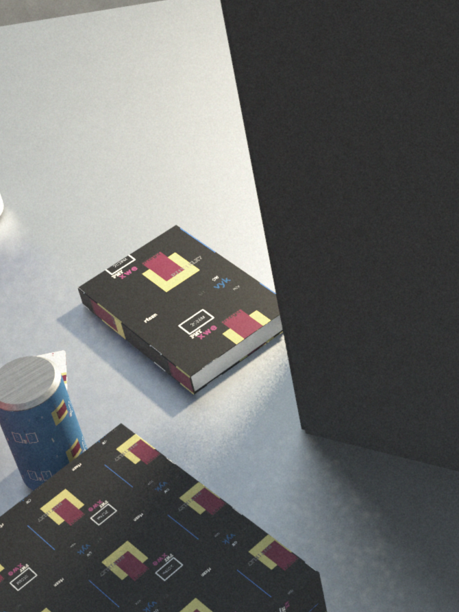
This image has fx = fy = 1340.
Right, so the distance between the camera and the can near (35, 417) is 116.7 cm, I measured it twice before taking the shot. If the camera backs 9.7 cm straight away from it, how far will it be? 126.4 cm
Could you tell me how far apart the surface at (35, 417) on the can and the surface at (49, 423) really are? 1.7 cm
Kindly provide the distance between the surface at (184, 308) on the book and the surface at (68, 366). 13.1 cm
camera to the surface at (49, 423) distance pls 117.8 cm
